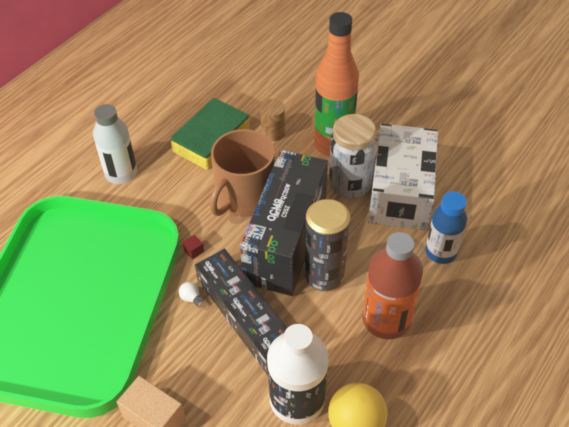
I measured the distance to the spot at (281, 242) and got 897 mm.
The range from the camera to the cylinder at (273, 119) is 1079 mm.
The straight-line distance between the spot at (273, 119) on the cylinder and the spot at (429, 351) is 391 mm.
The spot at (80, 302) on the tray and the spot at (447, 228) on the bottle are 456 mm apart.
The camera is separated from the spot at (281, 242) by 897 mm.
